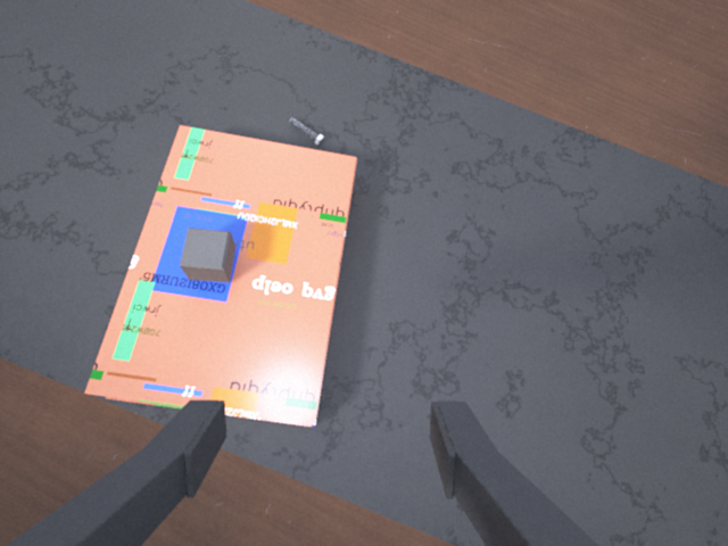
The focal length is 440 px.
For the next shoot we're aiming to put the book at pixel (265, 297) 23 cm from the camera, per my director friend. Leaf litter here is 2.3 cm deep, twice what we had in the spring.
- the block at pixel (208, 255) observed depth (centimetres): 25
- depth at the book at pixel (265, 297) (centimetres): 27
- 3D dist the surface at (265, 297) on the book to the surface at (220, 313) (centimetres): 3
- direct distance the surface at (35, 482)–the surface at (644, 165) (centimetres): 49
